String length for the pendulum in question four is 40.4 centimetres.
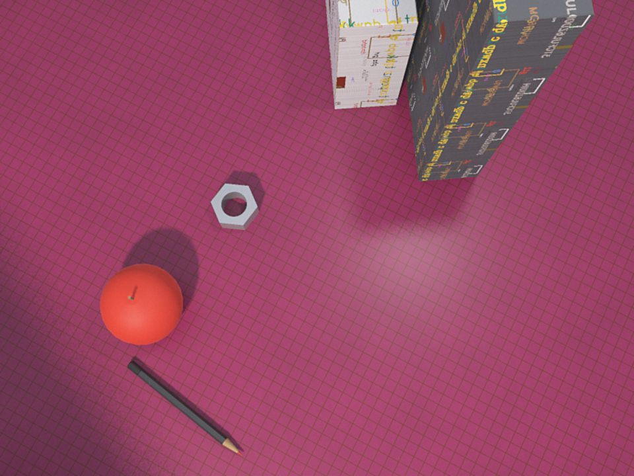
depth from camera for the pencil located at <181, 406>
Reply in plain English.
About 63 centimetres from the camera.
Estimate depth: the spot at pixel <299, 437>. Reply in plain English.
Estimated at 63.2 centimetres.
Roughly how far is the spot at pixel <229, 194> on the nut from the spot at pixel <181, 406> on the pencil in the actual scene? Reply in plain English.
My estimate is 20 centimetres.
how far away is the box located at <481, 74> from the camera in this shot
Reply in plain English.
Close to 45.8 centimetres.
